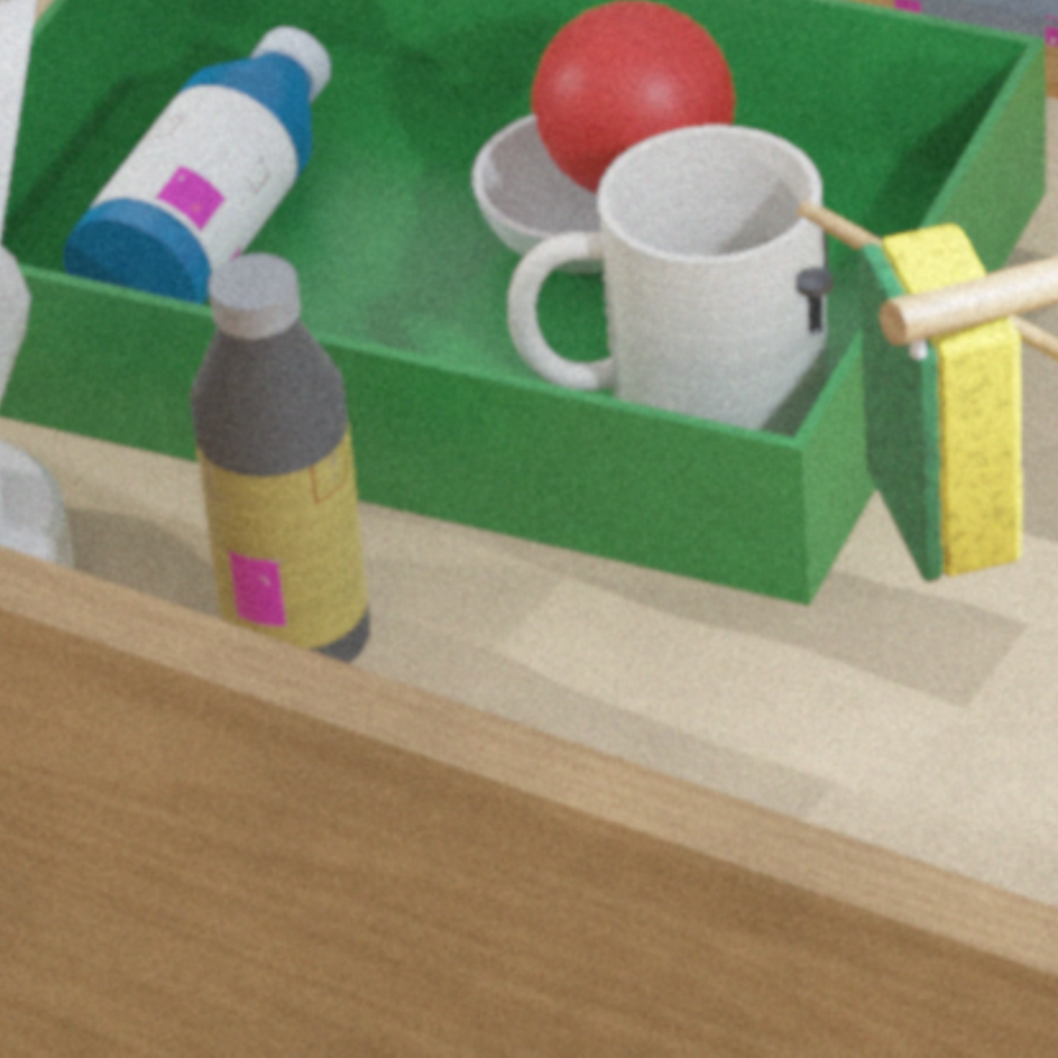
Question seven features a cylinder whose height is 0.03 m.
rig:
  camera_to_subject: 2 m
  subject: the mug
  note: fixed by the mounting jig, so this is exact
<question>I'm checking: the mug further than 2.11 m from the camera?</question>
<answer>No</answer>
